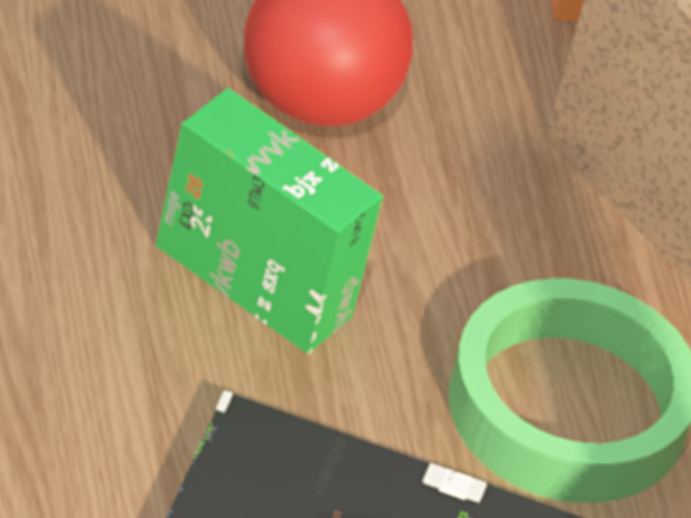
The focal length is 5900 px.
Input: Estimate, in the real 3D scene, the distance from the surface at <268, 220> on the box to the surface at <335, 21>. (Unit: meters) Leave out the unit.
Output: 0.11
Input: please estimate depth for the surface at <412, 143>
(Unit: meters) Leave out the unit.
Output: 2.42
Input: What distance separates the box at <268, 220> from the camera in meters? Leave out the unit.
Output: 2.3
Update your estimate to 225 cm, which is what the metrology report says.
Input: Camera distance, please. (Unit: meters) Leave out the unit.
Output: 2.25
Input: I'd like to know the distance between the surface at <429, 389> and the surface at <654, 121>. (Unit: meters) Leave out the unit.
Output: 0.14
